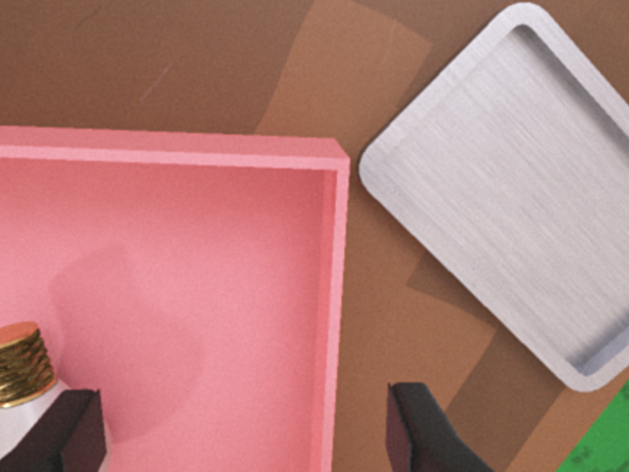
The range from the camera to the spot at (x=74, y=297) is 10 in.
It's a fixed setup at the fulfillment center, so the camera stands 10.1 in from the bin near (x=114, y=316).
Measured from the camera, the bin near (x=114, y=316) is 10.1 in away.
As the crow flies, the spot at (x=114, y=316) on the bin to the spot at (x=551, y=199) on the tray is 7.7 in.
